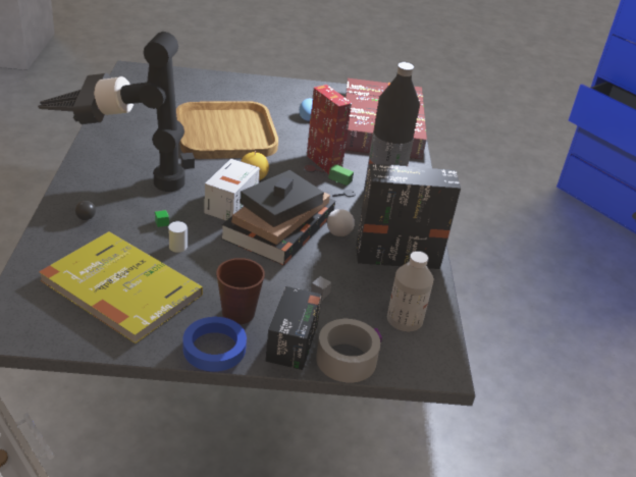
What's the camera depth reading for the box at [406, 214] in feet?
4.8
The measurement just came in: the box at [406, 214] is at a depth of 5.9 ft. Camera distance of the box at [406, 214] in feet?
5.9
